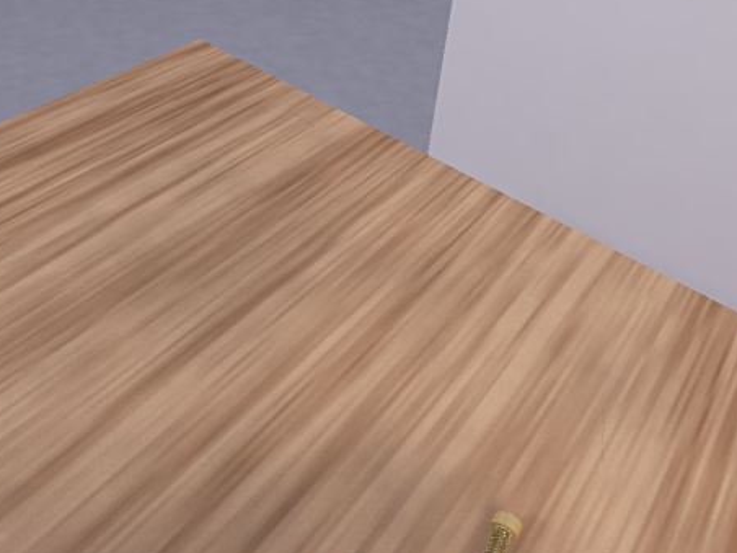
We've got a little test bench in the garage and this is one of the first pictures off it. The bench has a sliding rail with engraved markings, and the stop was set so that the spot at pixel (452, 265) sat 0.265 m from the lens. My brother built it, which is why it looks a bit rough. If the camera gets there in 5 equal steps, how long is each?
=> 0.053 m
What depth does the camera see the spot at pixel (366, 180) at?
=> 0.303 m
